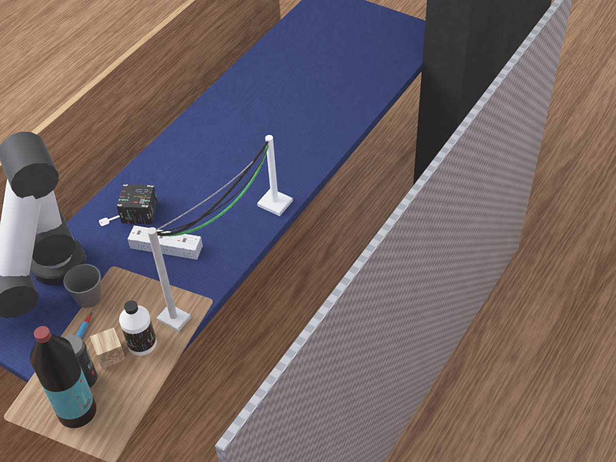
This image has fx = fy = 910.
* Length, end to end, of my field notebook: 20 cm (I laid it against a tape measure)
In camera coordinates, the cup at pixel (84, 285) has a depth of 226 cm.
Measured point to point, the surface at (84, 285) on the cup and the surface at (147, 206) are 26 cm apart.
